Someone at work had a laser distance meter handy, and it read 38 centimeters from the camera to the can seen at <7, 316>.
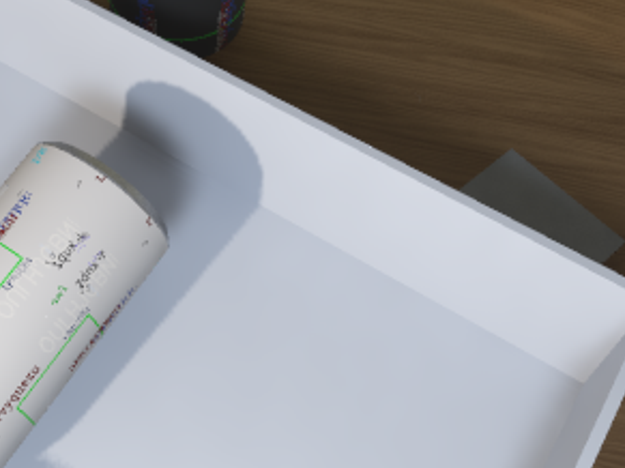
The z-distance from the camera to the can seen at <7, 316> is 38 centimeters.
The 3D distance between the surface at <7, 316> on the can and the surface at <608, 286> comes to 23 centimeters.
